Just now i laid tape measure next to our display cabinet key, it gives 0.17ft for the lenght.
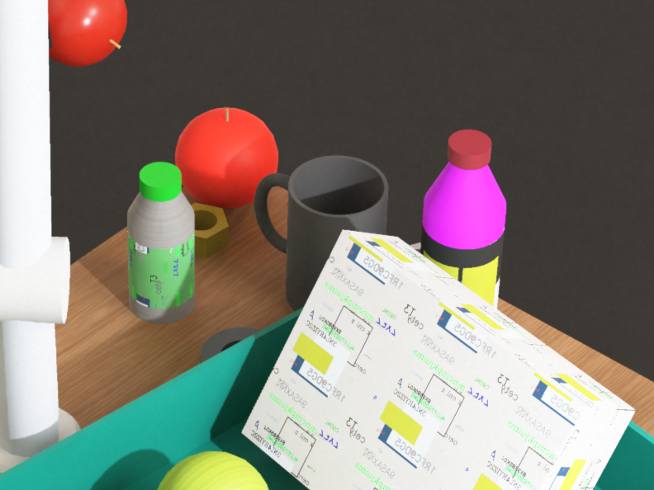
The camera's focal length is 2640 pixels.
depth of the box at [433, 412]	5.6ft
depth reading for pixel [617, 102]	11.6ft
